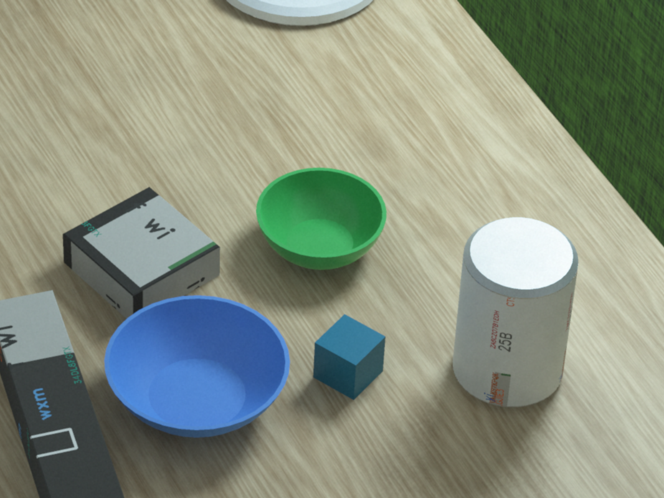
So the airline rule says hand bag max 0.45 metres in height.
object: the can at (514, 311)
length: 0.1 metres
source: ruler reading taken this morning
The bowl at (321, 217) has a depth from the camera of 1.54 metres.
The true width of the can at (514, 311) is 0.06 metres.
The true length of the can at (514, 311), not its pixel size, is 0.1 metres.
